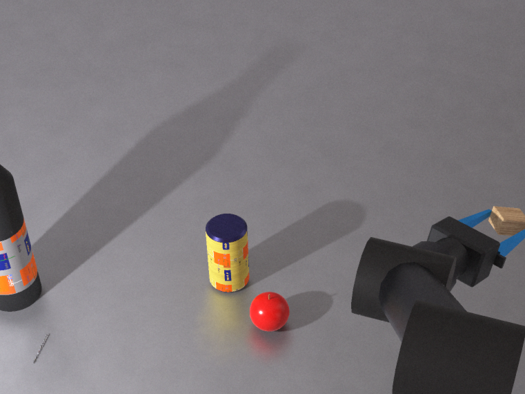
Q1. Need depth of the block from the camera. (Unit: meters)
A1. 1.49 m

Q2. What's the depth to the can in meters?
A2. 1.56 m

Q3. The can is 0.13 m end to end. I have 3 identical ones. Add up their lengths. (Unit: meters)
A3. 0.39 m

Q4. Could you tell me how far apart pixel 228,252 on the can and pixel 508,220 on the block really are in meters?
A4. 0.43 m

